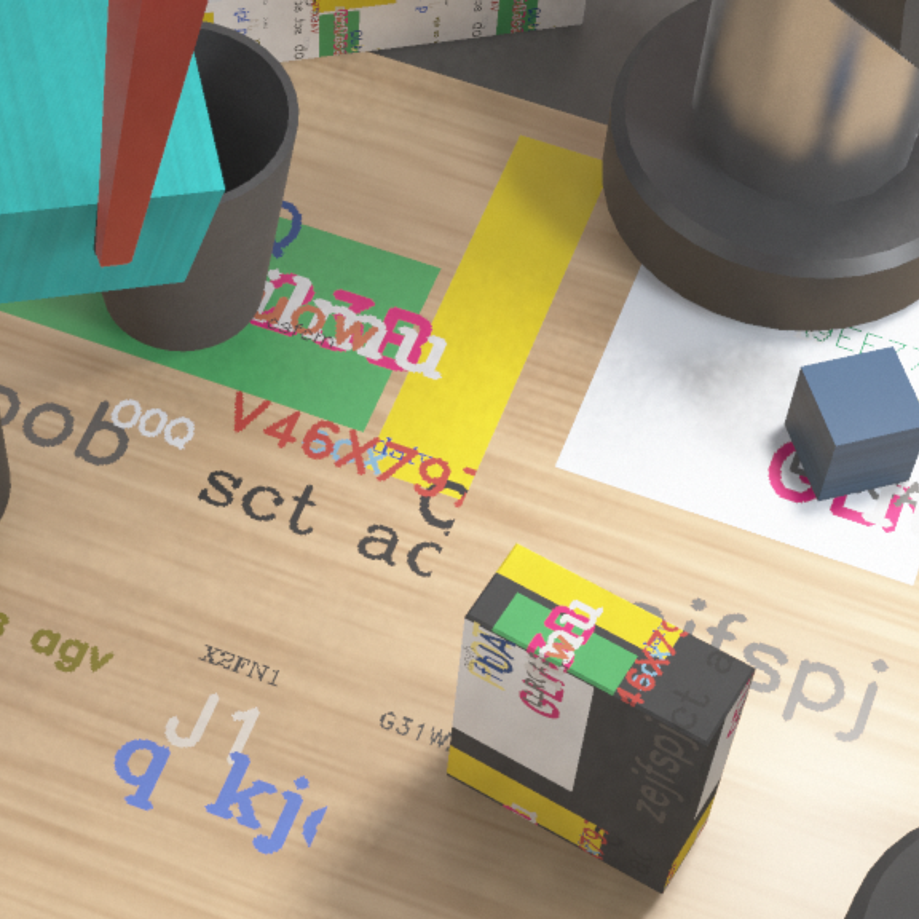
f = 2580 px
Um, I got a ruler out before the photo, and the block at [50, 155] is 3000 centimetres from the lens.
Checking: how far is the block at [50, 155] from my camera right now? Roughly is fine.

About 53 centimetres, going by the photo. Is 3000 centimetres a typo?

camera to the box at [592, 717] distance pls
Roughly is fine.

68 centimetres

